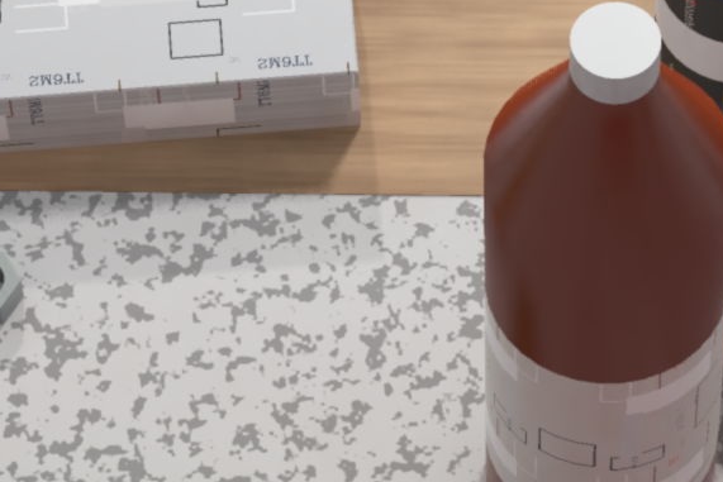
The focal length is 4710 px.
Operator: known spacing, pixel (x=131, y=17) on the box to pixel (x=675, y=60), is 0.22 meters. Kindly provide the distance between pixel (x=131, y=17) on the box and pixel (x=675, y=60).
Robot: It comes to 0.22 meters.
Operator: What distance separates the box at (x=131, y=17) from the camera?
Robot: 1.9 meters from the camera.
